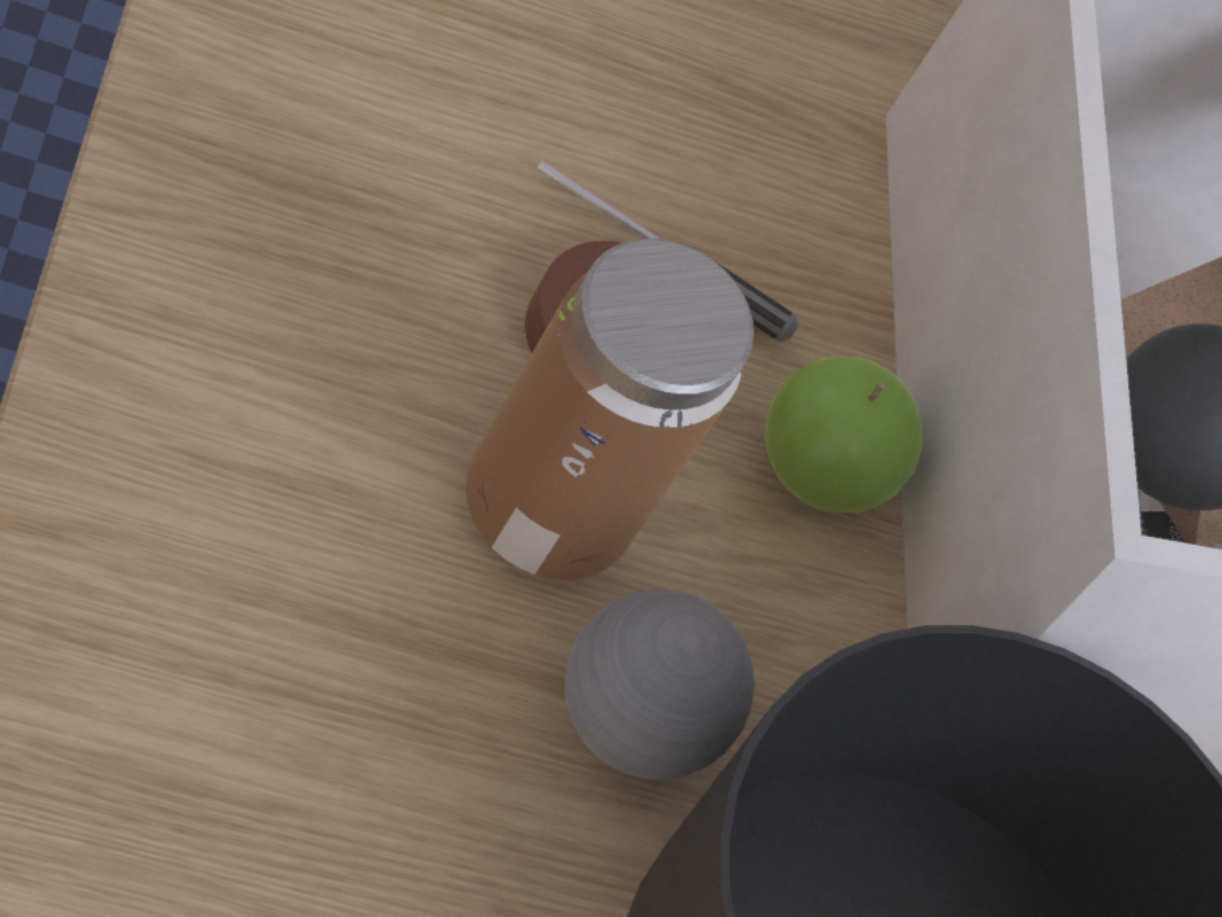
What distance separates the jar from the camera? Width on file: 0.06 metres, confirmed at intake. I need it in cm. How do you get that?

True size ≈ 6.0 cm (your figure)
Opposite edges: (530, 357), (686, 461)
Size in pixels = √((686 - 530)² + (461 - 357)²) = 187 px
Focal length ≈ 3170 px
Depth = focal length · true size / size in pixels = 3170 · 6.0 / 187 = 101.7 cm
